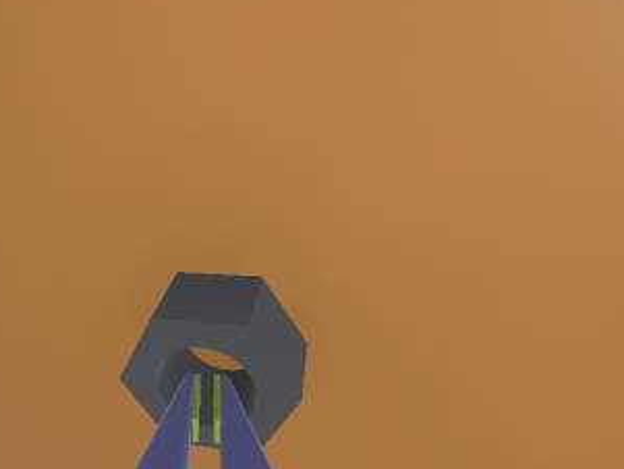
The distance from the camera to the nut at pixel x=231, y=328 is 10.5 centimetres.
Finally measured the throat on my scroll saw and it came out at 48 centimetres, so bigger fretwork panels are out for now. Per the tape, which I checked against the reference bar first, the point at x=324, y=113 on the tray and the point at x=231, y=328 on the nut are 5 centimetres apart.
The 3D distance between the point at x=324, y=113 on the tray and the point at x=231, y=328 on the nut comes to 5 centimetres.
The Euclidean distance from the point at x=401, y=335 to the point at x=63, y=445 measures 12.2 centimetres.
